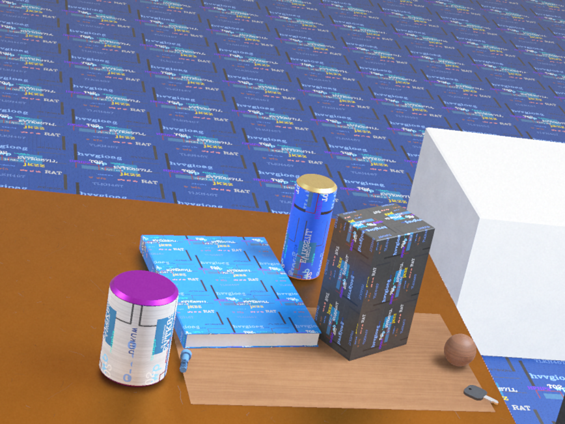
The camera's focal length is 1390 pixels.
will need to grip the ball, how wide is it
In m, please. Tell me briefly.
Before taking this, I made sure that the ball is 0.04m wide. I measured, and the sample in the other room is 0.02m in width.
0.04m
